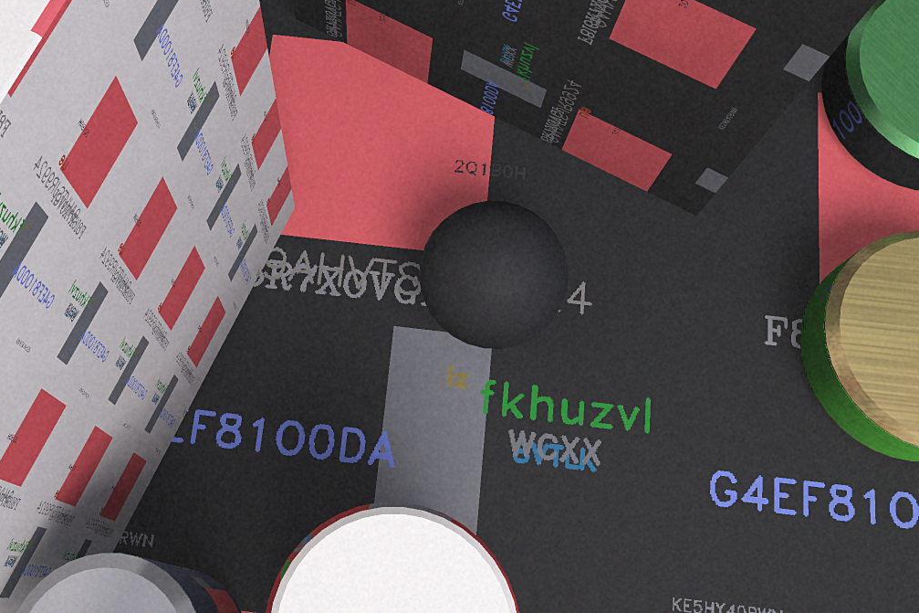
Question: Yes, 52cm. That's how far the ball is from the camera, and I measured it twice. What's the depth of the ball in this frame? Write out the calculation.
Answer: Distance from the camera = 52.0 cm (from the question)
There's nothing to calculate: the depth is 52.0 cm.
